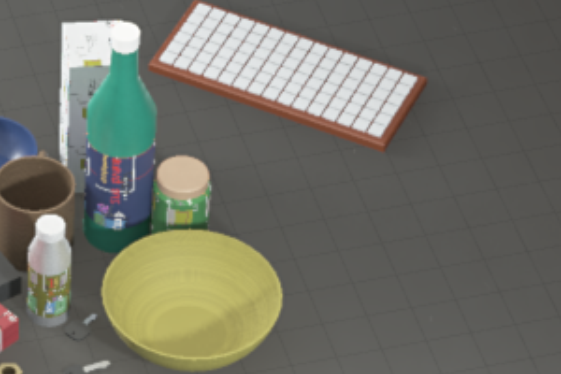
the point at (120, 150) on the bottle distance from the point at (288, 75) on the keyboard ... 0.4m
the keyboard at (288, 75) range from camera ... 4.3m
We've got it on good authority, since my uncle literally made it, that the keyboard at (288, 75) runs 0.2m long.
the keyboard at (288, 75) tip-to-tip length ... 0.2m
